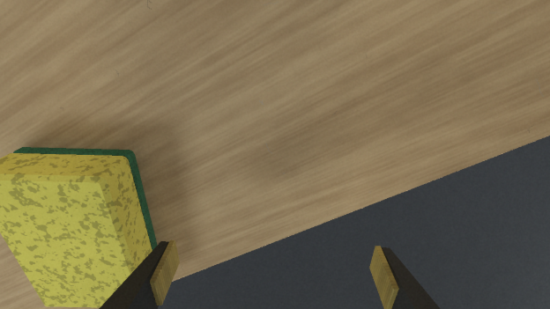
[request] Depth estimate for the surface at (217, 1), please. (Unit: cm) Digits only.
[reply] 10.9
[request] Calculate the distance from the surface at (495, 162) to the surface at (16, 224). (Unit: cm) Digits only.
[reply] 114.7
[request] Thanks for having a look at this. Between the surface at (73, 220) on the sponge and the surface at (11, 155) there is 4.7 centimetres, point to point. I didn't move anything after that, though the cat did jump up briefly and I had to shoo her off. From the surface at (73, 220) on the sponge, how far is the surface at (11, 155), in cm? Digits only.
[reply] 4.7
